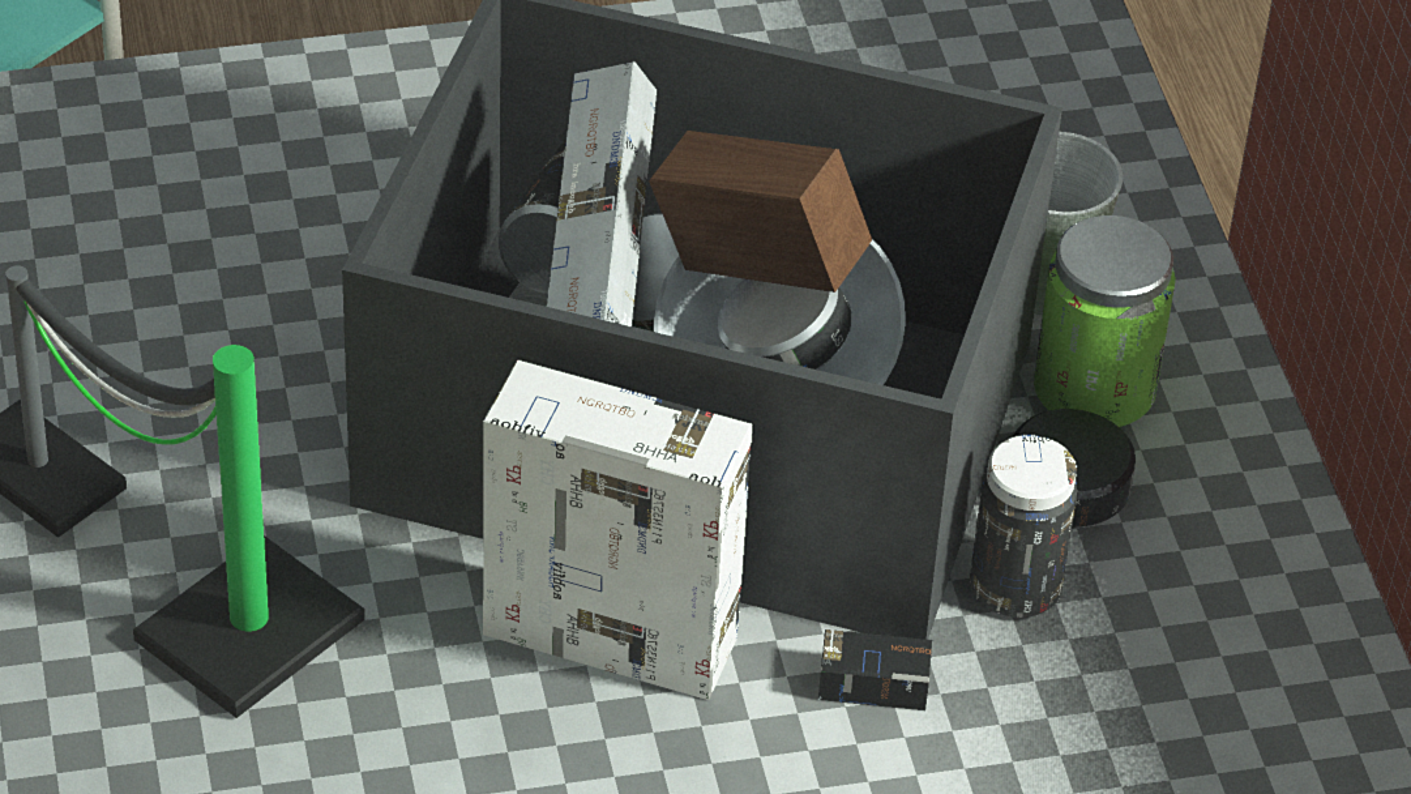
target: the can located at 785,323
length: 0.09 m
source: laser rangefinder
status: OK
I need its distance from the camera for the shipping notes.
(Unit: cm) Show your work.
True size ≈ 9.0 cm, as given
Endpoints: (718, 318), (849, 330)
Size in pixels = √((849 - 718)² + (330 - 318)²) = 132 px
Focal length ≈ 4080 px
Distance from the camera = focal length × true size / size in pixels = 4080 × 9.0 / 132 = 278.2 cm
